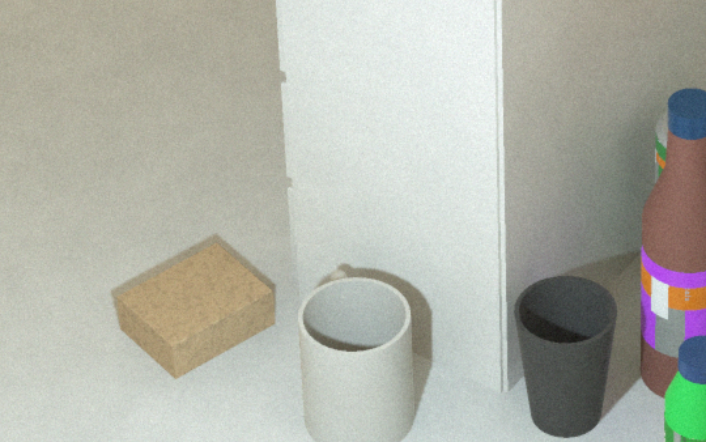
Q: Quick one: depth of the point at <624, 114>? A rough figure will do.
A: 2.7 meters
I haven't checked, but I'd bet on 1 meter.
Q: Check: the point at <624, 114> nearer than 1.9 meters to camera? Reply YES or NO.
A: NO
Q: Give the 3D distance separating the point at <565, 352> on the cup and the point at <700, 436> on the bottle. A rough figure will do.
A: 0.1 meters
